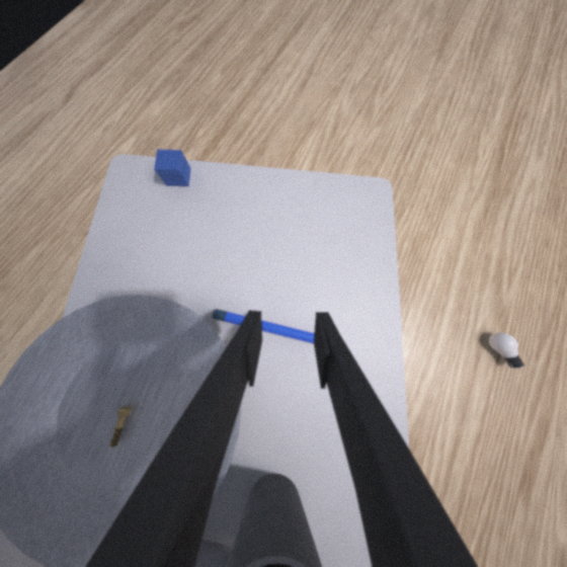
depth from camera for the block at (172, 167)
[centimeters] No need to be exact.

22 centimetres

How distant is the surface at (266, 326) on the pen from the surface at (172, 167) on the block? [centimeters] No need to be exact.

20 centimetres

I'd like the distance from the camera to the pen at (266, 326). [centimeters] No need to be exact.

20 centimetres

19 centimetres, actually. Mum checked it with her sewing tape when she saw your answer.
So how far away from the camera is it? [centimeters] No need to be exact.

19 centimetres

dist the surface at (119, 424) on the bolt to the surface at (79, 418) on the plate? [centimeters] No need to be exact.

4 centimetres

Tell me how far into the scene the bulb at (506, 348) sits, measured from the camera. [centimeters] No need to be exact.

19 centimetres

